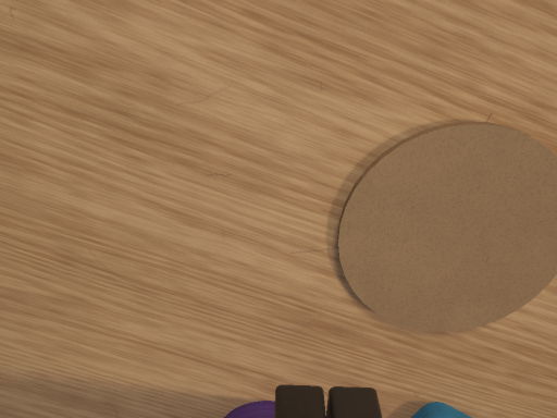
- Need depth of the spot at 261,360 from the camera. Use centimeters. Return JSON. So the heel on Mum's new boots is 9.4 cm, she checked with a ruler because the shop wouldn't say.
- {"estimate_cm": 25.3}
